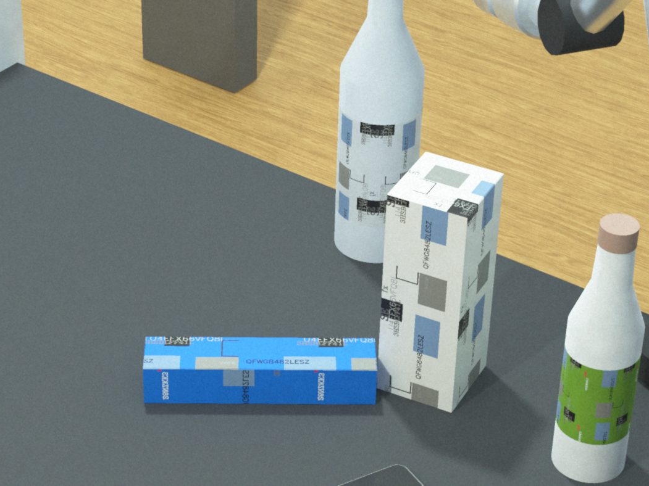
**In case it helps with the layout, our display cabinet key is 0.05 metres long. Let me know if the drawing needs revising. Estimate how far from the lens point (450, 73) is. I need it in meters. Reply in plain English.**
Around 3.48 metres.

